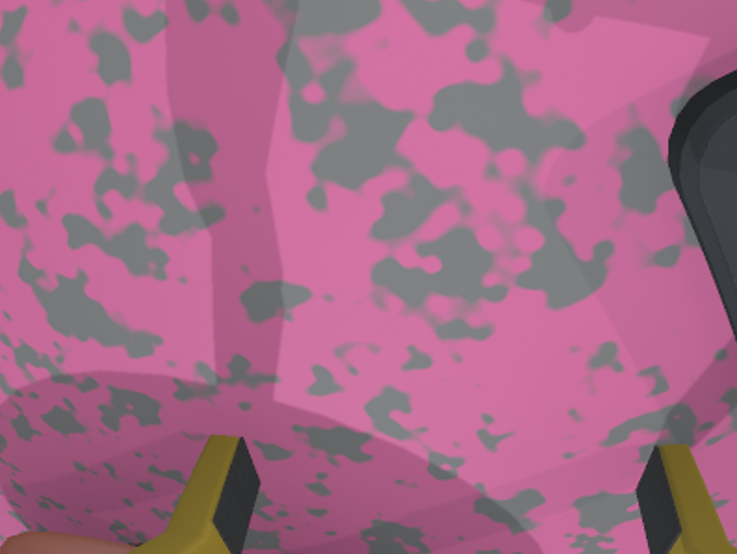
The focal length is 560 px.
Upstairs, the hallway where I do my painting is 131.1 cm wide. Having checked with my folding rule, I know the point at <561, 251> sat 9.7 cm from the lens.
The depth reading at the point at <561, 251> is 9.7 cm.
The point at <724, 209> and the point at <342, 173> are 6.5 cm apart.
